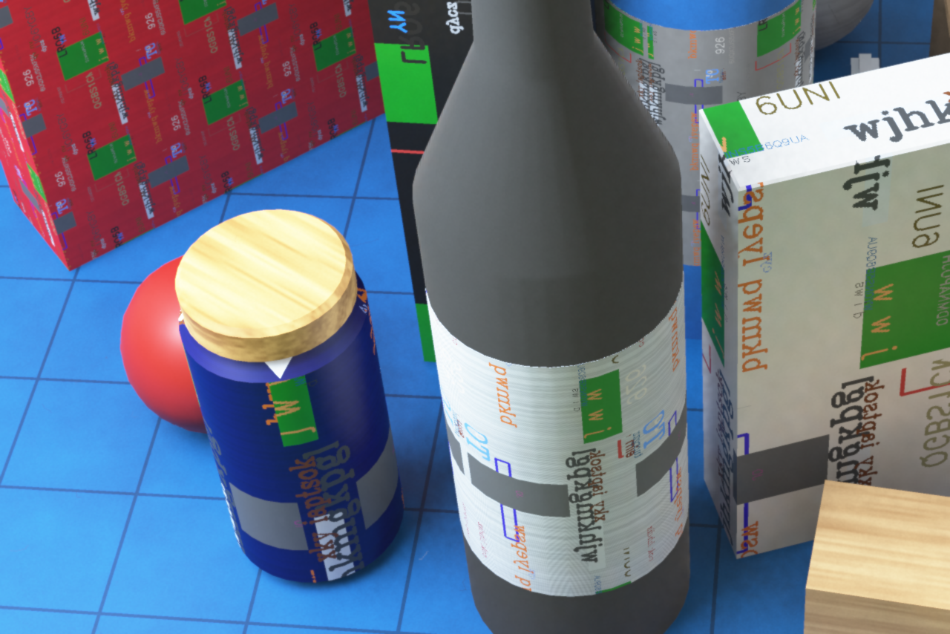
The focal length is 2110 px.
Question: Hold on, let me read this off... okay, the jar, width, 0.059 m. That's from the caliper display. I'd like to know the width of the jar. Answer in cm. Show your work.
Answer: True span ≈ 5.9 cm, as given
There's nothing to calculate: the width is 5.9 cm.
